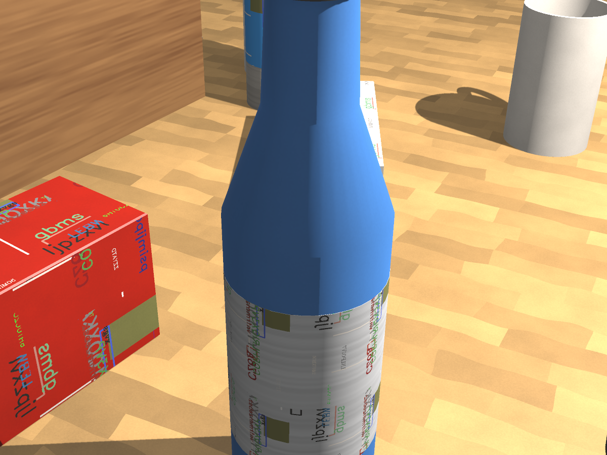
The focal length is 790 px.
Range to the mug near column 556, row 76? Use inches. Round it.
23 inches

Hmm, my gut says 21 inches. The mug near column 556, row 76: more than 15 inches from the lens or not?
Yep

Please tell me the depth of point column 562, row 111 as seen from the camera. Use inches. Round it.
24 inches

